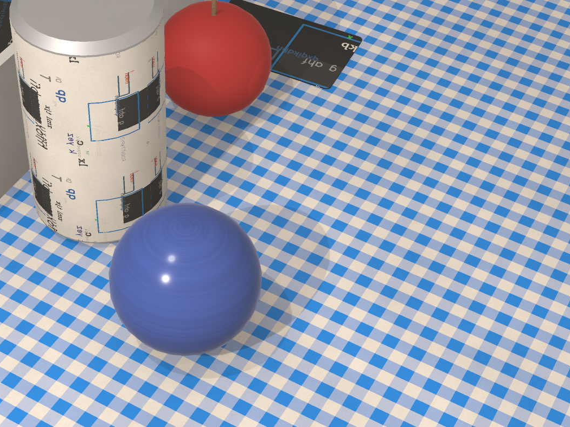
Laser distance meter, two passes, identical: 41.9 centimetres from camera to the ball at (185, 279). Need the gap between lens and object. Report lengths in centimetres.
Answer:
41.9 centimetres
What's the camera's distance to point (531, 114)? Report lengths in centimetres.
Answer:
57.5 centimetres
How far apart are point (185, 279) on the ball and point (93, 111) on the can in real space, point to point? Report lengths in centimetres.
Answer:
7.5 centimetres
